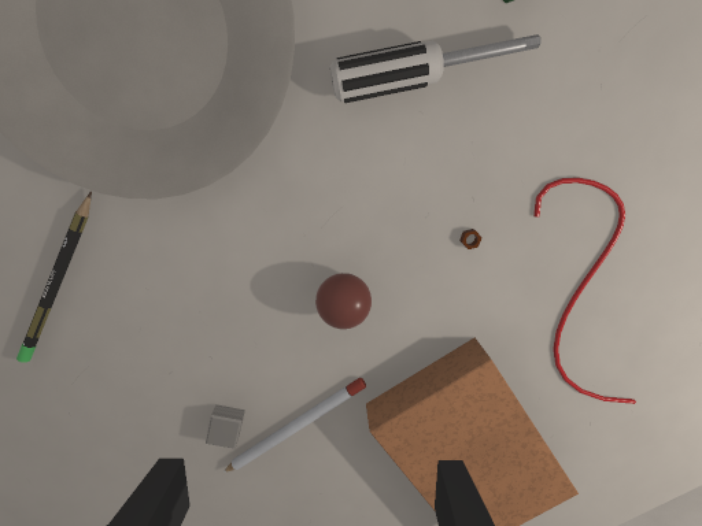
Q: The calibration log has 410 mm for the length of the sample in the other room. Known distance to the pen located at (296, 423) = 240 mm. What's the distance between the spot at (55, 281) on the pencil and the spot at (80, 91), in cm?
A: Straight line: 9.6 centimeters.
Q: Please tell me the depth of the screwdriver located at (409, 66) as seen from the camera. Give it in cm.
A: 17.5 centimeters from the camera.
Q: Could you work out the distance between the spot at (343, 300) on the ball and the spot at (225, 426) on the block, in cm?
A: I get 10.9 centimeters.
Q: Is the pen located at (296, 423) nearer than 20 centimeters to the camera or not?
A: Nope
